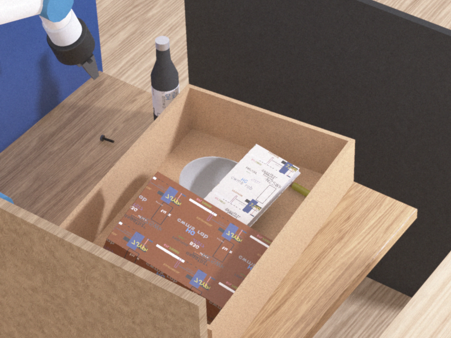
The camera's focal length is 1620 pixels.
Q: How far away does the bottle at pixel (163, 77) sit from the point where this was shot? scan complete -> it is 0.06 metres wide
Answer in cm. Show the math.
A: Real size = 6.0 cm (as stated)
Opposite edges: (150, 78), (178, 77)
Size in pixels = √((178 - 150)² + (78 - 77)²) = 28 px
Distance = focal length · real size / size in pixels = 1620 · 6.0 / 28 = 347.1 cm
